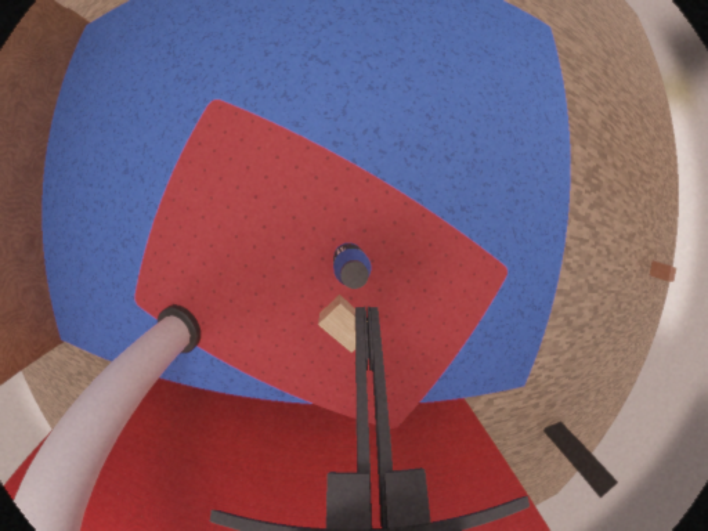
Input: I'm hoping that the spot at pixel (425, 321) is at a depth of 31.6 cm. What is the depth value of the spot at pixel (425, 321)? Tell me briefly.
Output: 41.5 cm or so.
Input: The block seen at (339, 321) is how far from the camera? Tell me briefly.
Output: Looks like 35.9 cm.
